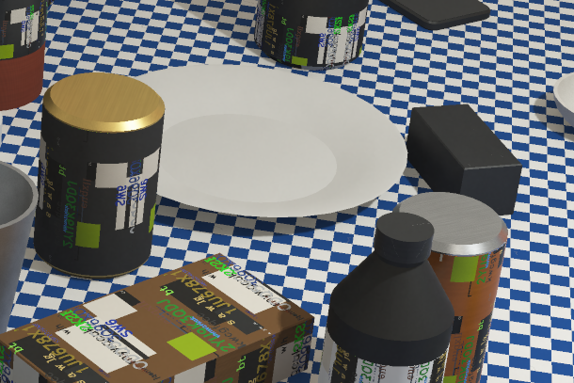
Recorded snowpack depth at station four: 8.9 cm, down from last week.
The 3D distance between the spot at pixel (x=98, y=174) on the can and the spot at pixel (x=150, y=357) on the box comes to 14.3 cm.
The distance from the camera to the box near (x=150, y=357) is 114.7 cm.
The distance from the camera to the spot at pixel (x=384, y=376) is 106.8 cm.
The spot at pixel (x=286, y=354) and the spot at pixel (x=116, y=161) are 15.7 cm apart.
